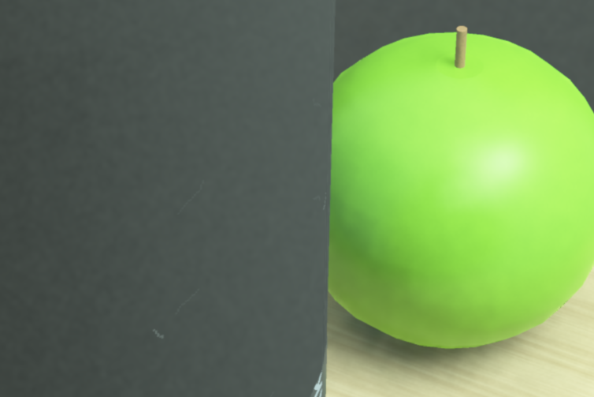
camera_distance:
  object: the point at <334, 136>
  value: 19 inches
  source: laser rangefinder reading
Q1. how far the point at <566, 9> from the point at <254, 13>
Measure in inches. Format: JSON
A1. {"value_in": 20.8}

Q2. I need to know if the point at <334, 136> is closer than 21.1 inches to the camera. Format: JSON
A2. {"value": true}

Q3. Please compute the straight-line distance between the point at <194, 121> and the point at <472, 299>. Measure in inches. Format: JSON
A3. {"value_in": 8.9}

